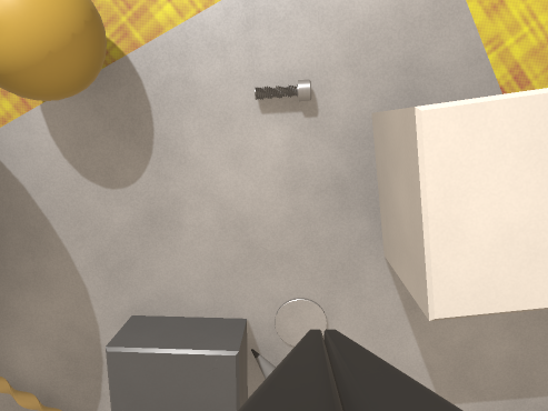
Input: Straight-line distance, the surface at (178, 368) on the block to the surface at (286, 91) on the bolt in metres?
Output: about 0.111 m
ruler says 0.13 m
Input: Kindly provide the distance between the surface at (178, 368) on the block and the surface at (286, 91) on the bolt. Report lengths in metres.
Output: 0.13 m
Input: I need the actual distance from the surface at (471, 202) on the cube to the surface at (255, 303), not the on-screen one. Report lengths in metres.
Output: about 0.119 m
